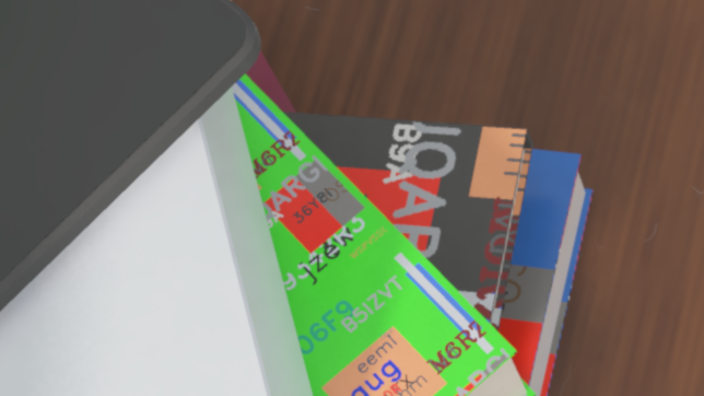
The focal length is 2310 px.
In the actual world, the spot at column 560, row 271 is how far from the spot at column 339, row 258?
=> Approx. 93 mm.
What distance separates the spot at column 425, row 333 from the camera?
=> Approx. 603 mm.
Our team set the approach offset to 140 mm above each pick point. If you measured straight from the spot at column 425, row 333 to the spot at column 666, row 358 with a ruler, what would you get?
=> Approx. 105 mm.
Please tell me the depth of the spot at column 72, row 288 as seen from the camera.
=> Approx. 561 mm.
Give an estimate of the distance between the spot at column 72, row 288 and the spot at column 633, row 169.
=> Approx. 215 mm.
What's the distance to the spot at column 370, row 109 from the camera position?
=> Approx. 740 mm.
